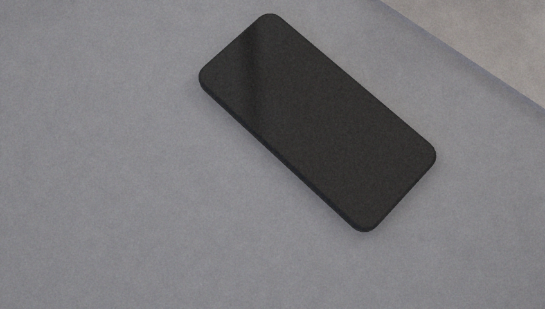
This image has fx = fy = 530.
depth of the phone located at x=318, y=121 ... 14 inches
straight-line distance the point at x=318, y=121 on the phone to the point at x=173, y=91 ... 4 inches
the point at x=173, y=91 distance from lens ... 14 inches
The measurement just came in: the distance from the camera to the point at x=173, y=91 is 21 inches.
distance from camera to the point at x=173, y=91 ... 21 inches
